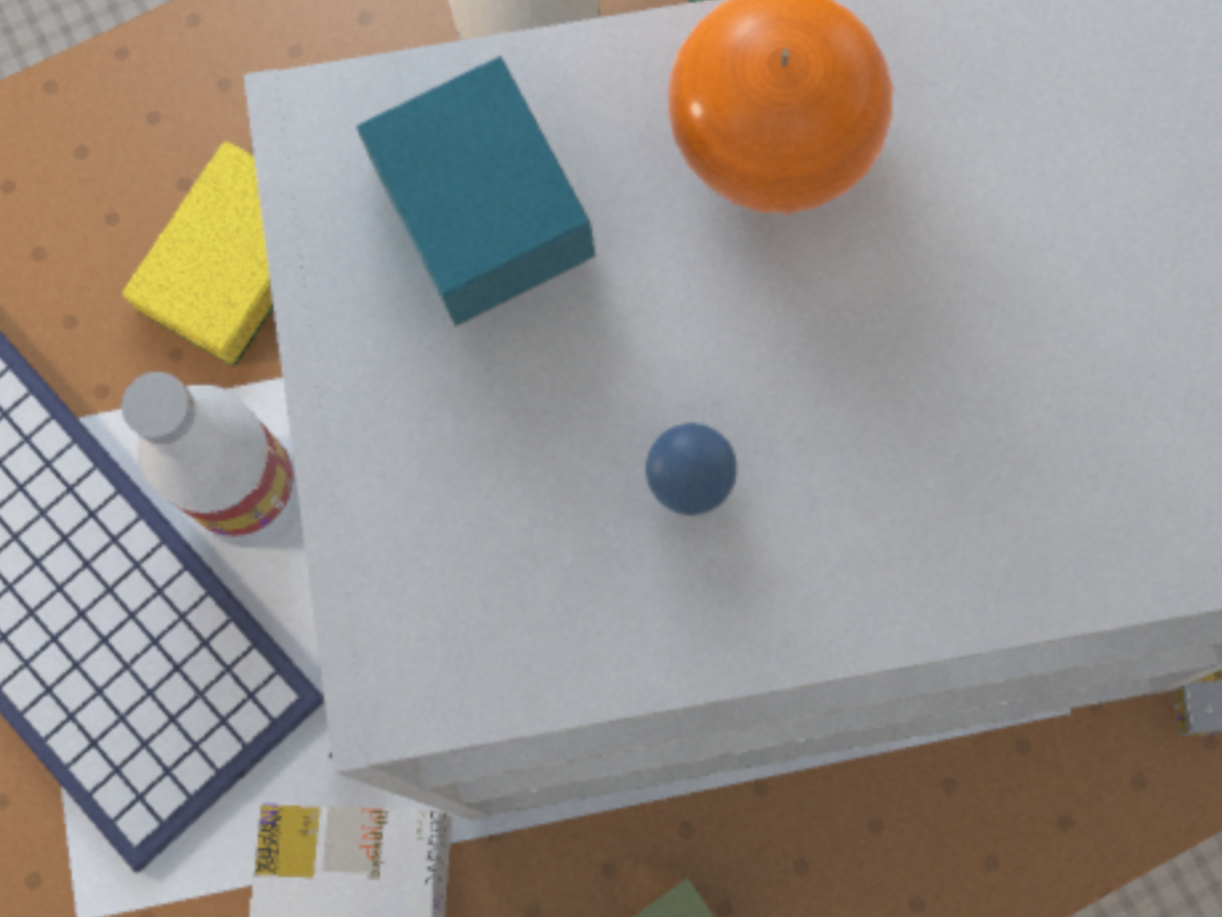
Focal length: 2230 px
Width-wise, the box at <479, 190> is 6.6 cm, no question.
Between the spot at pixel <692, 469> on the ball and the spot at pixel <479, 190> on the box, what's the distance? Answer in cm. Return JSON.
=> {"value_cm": 14.1}
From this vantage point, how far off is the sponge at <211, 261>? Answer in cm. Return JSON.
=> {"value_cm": 148.6}
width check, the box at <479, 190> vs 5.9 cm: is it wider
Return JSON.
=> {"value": true}
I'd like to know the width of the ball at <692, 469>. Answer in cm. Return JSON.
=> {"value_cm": 3.6}
